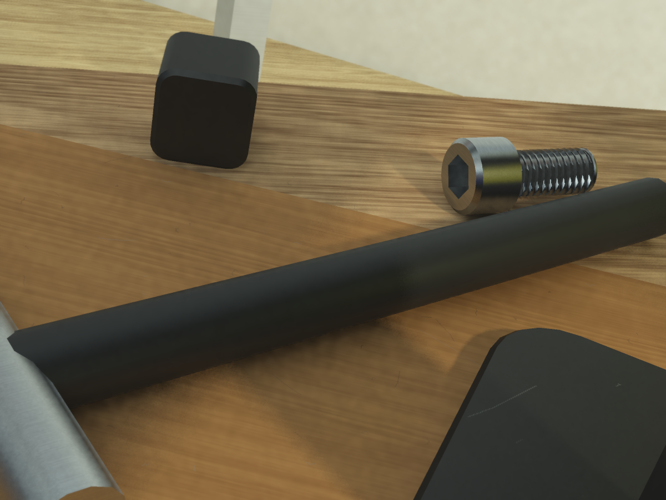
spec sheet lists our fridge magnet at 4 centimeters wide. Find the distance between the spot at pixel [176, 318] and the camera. 30.6 centimeters.
